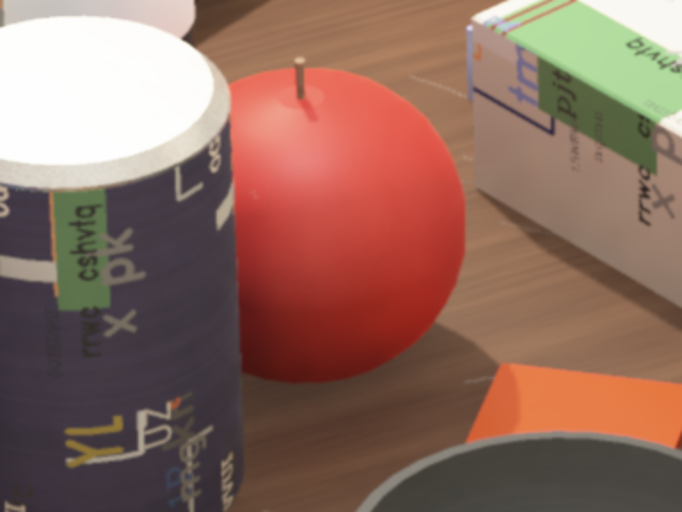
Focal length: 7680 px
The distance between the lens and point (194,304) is 1.8 metres.
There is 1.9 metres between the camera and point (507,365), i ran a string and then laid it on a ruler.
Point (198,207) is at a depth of 1.8 metres.
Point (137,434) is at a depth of 1.8 metres.
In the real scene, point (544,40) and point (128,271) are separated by 0.2 metres, point to point.
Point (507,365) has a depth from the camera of 1.9 metres.
